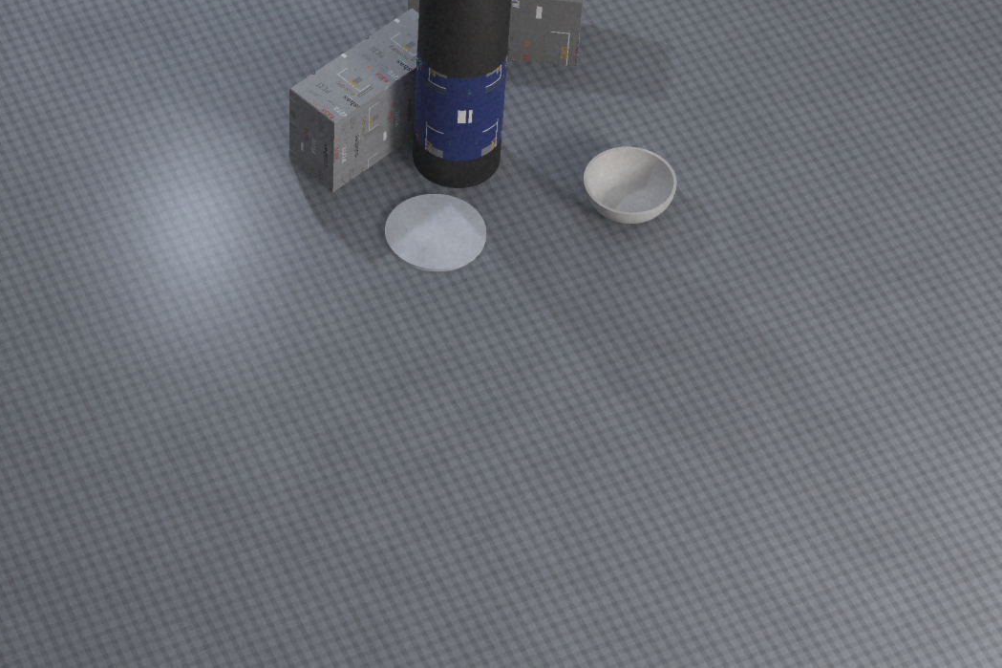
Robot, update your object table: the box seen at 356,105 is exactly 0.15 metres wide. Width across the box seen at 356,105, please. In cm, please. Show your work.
Physical size ≈ 15.0 cm (your figure)
No estimate is needed, so the answer is 15.0 cm.
